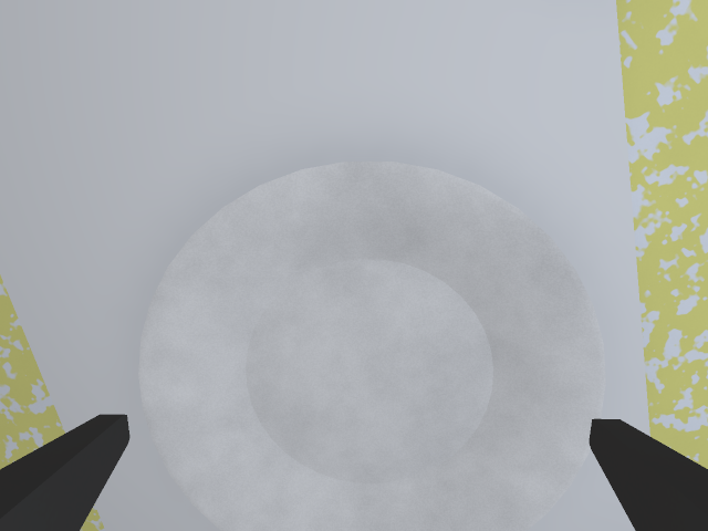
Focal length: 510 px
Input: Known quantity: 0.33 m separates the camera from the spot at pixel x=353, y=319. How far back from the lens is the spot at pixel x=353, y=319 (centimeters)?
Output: 33
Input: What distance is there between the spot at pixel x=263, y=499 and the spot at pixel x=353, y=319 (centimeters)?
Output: 14.4
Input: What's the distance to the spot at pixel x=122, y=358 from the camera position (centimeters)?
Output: 35
